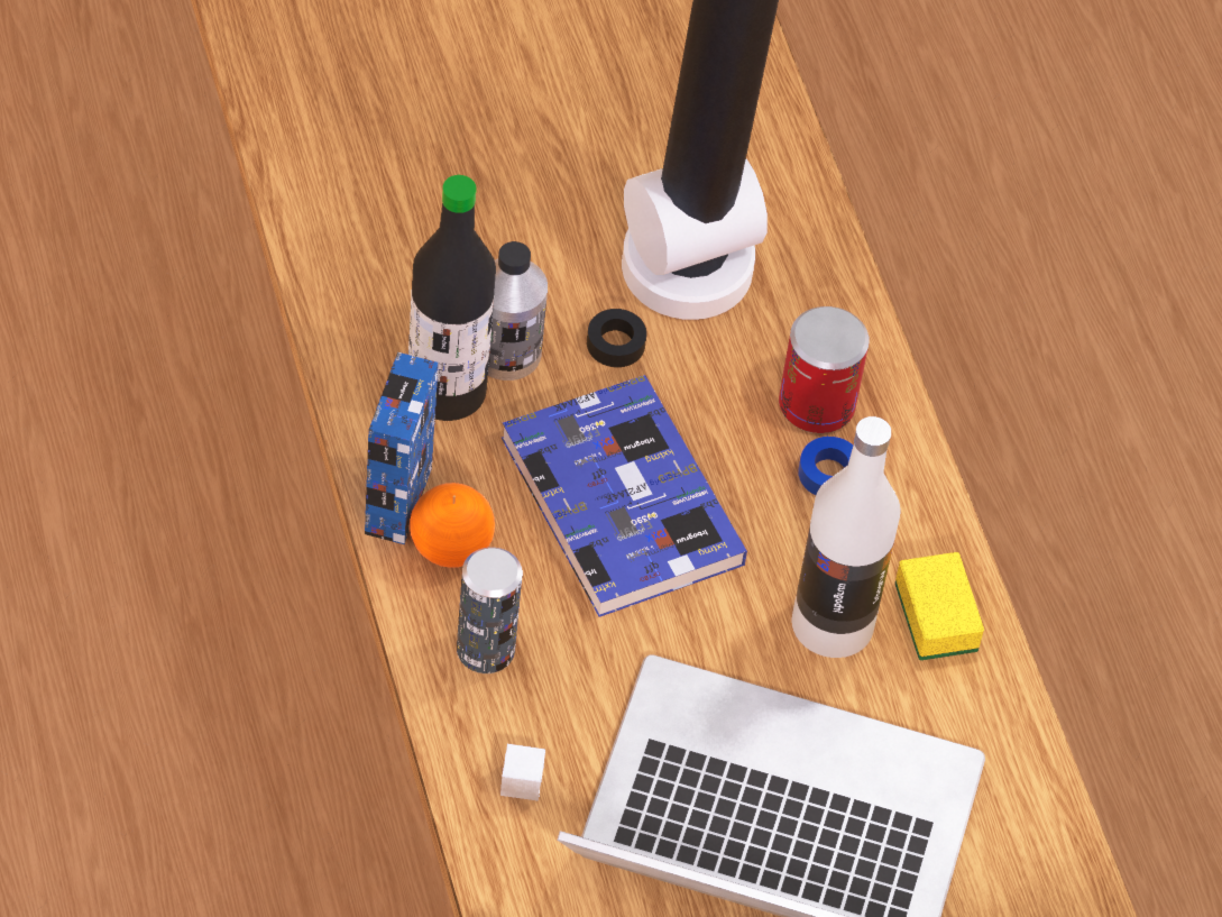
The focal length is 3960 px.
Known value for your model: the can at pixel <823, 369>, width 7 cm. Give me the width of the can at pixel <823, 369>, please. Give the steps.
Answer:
True size ≈ 7.0 cm (your figure)
There's nothing to calculate: the width is 7.0 cm.
